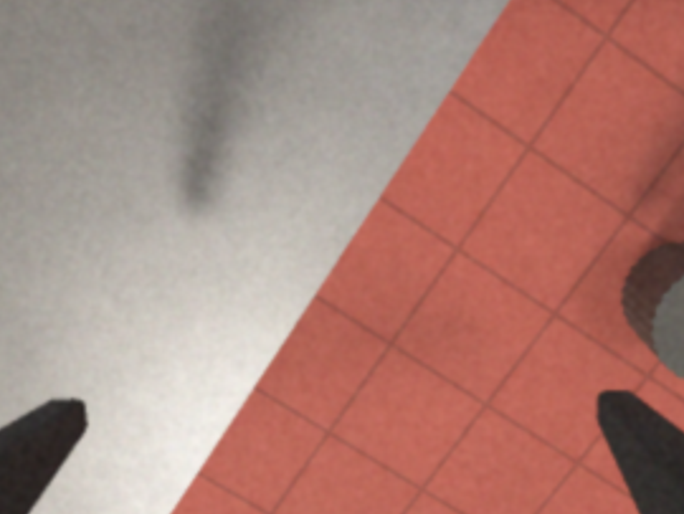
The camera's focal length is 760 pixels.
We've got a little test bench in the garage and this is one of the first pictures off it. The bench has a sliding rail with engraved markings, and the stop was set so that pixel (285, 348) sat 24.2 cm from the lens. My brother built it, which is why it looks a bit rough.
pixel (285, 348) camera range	24.2 cm.
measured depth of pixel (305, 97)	22.5 cm.
